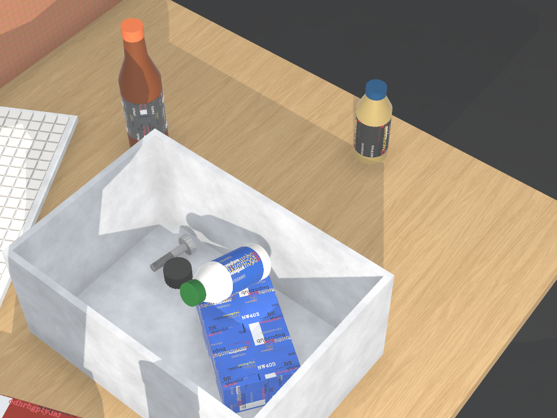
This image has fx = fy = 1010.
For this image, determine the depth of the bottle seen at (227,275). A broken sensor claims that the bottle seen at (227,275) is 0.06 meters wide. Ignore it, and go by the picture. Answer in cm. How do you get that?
Real size ~ 4.8 cm
Opposite edges: (215, 258), (233, 294)
Apparent size = sqrt((233 - 215)**2 + (294 - 258)**2) = 40 px
Depth = focal length * real size / apparent size = 1010 * 4.8 / 40 = 121.2 cm
